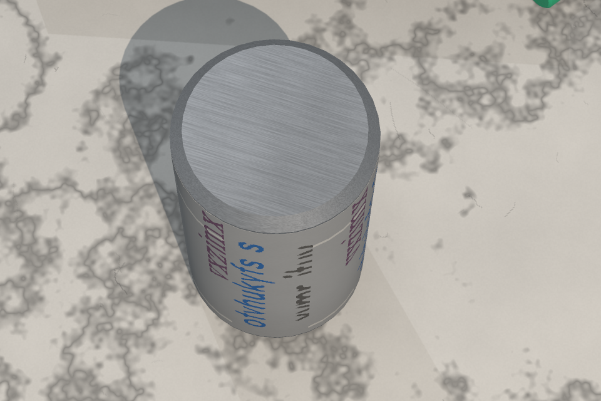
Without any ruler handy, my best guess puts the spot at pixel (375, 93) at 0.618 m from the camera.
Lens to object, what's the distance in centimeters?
63.6 centimetres or so.
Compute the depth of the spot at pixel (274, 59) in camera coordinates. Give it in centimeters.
About 50.6 centimetres from the camera.
